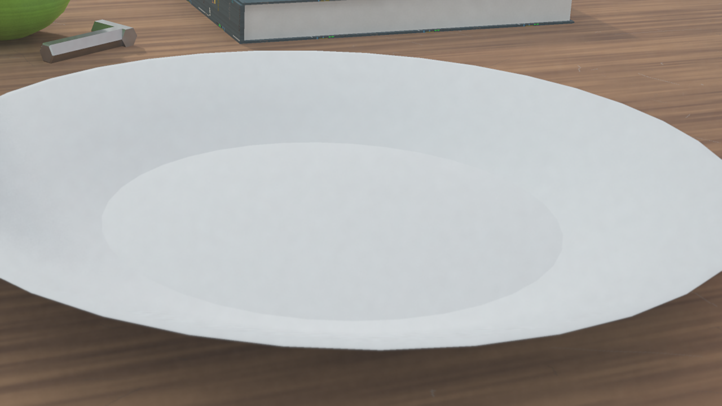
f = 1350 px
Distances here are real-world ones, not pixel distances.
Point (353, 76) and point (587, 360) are 187 mm apart.
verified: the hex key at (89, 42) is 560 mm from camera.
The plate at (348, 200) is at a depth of 413 mm.
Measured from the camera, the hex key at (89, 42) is 560 mm away.
